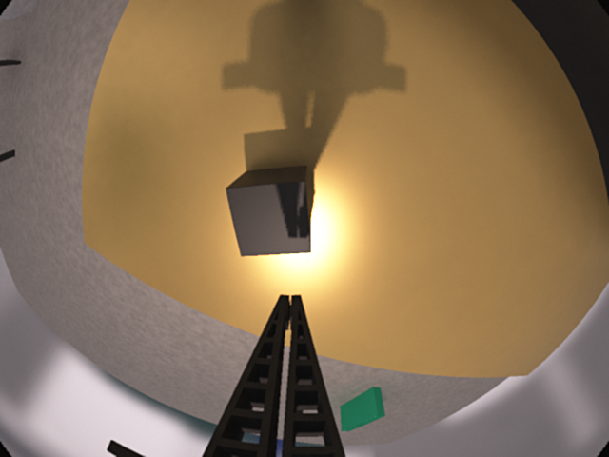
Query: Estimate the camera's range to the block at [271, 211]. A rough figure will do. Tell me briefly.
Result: 0.15 meters, roughly.
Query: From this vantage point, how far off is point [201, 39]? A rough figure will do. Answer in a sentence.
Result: I'd say 0.14 meters.
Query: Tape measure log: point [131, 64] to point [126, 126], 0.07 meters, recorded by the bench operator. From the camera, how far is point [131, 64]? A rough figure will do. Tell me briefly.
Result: 0.15 meters.
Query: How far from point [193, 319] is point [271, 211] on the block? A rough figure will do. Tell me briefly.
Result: 1.68 meters
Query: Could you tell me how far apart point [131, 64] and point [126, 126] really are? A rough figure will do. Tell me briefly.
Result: According to the information above, 0.07 meters.
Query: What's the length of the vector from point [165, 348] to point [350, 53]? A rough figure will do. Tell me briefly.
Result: 2.47 meters
